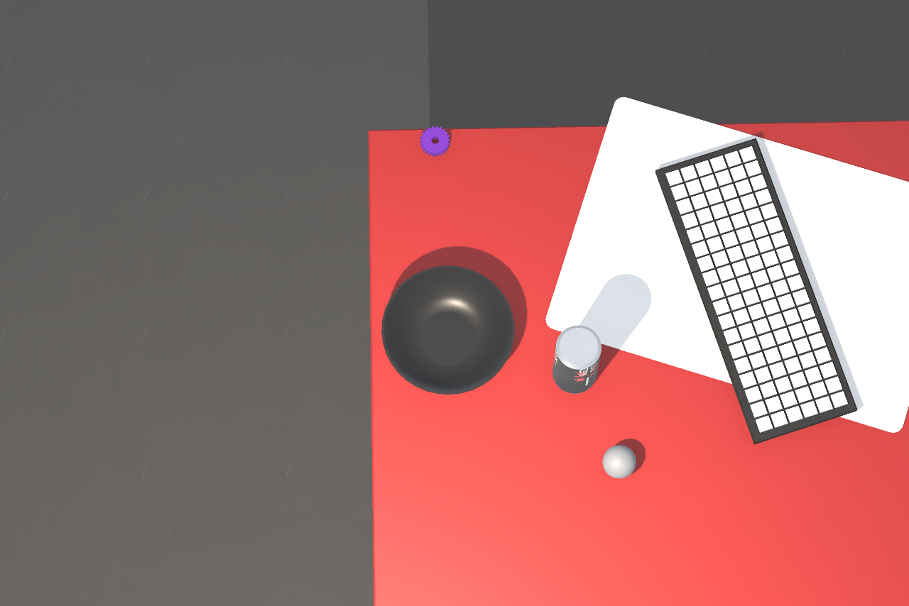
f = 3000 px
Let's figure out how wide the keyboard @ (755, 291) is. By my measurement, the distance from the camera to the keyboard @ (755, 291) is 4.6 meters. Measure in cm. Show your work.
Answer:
Depth = 460.0 cm (given)
Edges: (705, 308), (805, 272)
Size in pixels = √((805 - 705)² + (308 - 272)²) = 106 px
Physical size = depth · size in pixels / focal length = 460.0 · 106 / 3000 = 16.3 cm
